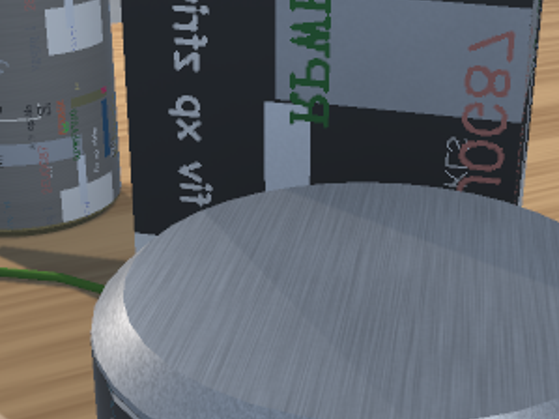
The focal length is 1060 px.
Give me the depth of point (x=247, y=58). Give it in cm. 17.7 cm
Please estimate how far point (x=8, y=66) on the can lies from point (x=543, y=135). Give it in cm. 26.5 cm
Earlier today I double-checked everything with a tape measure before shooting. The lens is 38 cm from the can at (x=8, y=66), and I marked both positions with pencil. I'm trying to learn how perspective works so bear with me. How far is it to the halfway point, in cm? 19 cm
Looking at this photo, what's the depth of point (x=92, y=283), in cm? 36.8 cm
